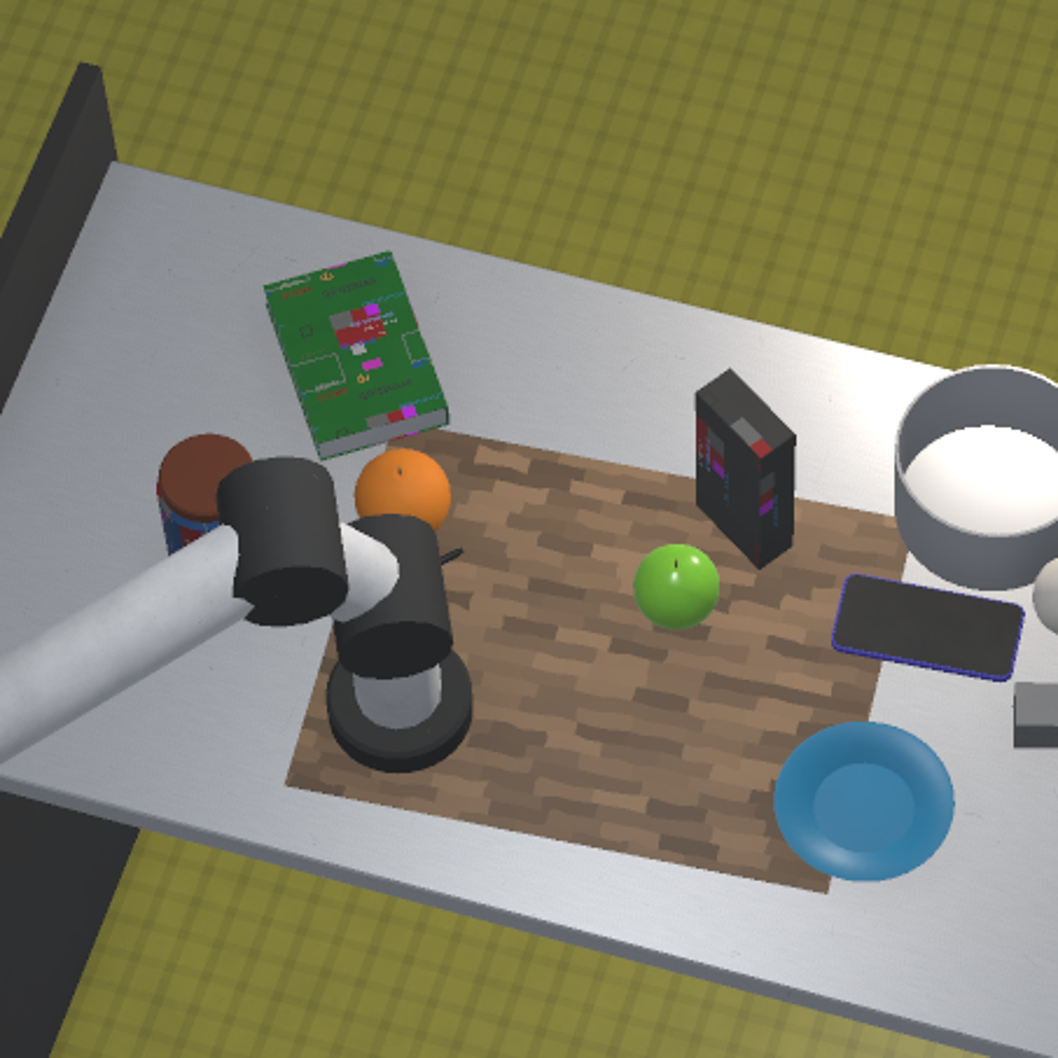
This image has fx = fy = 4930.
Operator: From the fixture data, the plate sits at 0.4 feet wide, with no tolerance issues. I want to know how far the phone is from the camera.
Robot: 11.4 feet
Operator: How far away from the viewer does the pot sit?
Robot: 11.6 feet
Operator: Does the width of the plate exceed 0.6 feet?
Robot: no
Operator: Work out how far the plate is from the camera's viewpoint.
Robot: 11.1 feet
